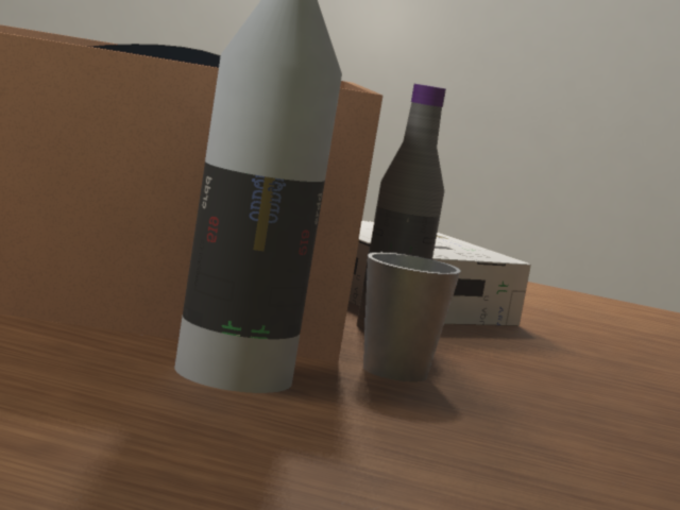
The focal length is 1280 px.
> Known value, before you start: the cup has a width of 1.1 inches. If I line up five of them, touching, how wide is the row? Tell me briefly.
Going by the figure you gave, it's 5.5 inches.
